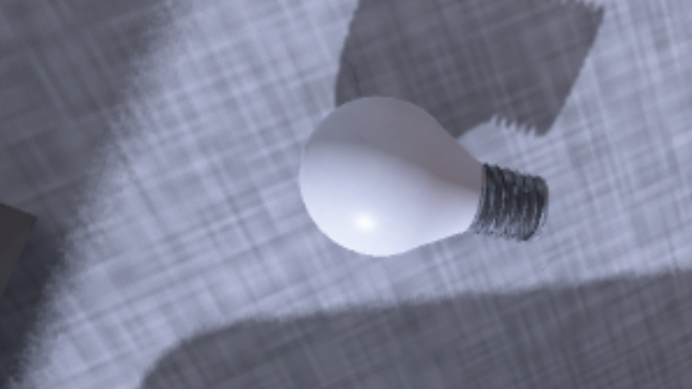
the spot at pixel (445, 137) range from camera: 13.2 centimetres.
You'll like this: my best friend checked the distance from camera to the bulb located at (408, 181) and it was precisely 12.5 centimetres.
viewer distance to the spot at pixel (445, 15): 14.7 centimetres.
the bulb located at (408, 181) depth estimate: 12.5 centimetres.
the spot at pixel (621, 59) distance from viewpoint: 15.3 centimetres.
